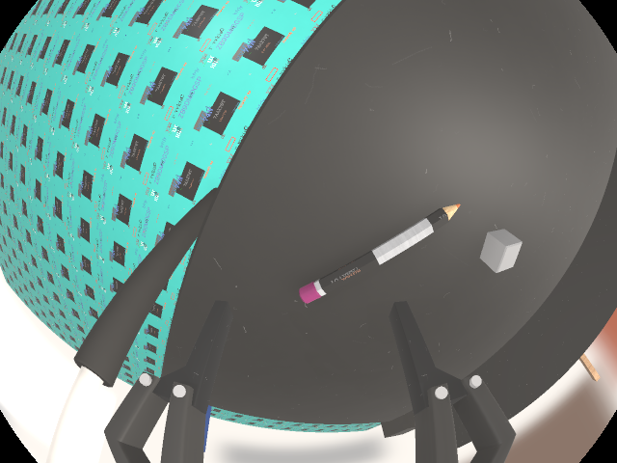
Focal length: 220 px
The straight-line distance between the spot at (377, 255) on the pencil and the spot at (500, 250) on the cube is 100 mm.
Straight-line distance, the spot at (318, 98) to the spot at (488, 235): 153 mm.
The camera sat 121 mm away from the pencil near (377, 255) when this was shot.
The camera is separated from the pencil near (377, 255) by 121 mm.
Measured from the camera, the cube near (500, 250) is 117 mm away.
